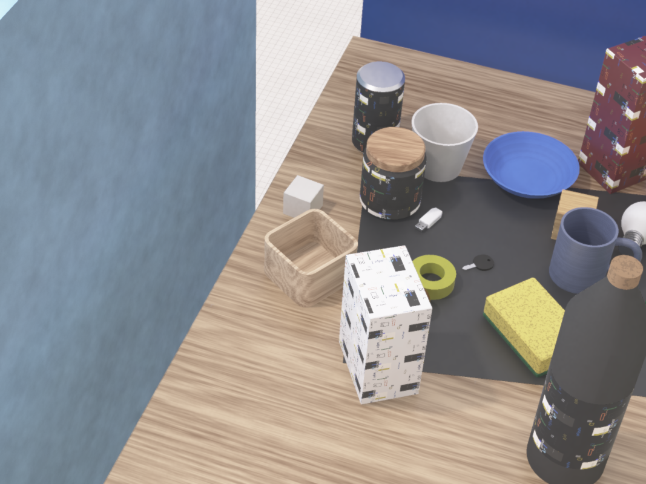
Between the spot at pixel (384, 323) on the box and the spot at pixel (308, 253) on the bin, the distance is 0.9 ft.
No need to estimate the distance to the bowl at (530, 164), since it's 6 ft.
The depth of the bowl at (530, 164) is 6 ft.
